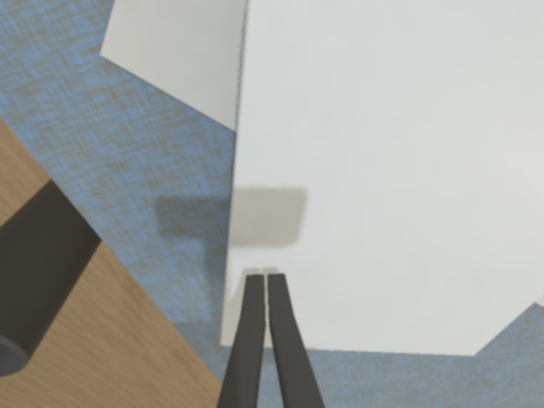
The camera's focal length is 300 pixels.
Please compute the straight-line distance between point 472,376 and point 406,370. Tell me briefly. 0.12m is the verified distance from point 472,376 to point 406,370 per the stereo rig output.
It comes to 0.12m.
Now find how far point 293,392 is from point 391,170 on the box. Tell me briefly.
It comes to 0.115m.
